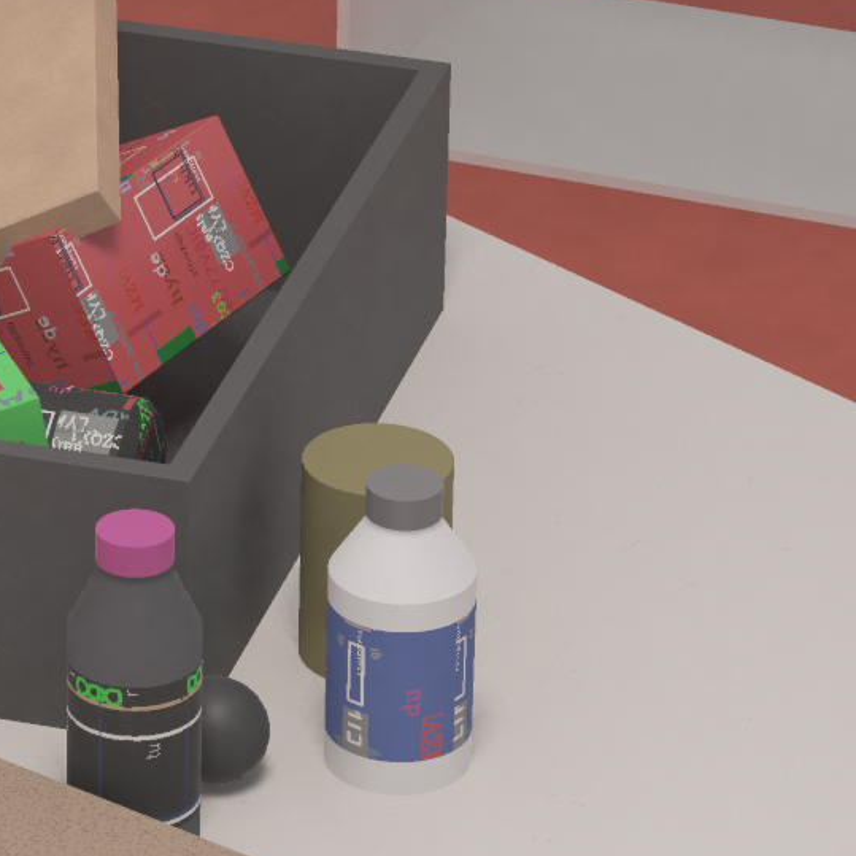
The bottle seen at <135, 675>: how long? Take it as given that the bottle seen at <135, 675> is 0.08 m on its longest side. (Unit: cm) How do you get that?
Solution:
True size = 8.0 cm (from the question)
No estimate is needed, so the answer is 8.0 cm.
